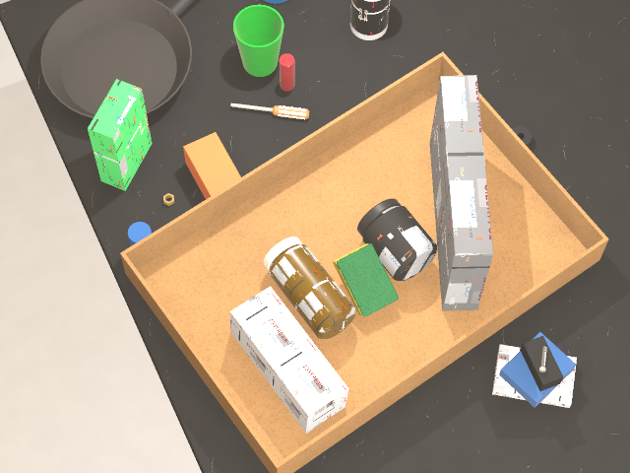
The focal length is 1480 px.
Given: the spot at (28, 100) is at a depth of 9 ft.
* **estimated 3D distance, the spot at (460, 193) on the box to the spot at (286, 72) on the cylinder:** 1 ft
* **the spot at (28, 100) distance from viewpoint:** 9 ft
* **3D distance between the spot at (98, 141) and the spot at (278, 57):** 1 ft
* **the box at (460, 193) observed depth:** 6 ft
